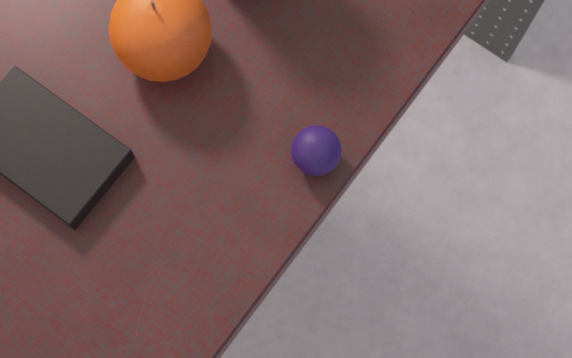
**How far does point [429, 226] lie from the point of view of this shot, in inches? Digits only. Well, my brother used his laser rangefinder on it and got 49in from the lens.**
49

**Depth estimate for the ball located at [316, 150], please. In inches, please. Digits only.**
22.1

